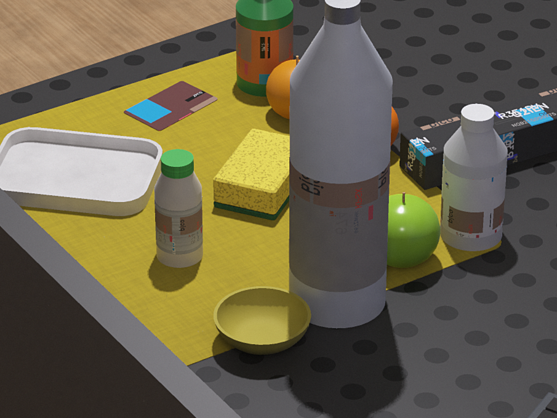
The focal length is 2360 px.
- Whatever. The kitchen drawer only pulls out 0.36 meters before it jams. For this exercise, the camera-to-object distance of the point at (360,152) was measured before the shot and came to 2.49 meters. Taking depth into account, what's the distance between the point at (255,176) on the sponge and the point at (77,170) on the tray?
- About 0.23 meters
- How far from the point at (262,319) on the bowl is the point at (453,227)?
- About 0.27 meters
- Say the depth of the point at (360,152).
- 2.49 meters
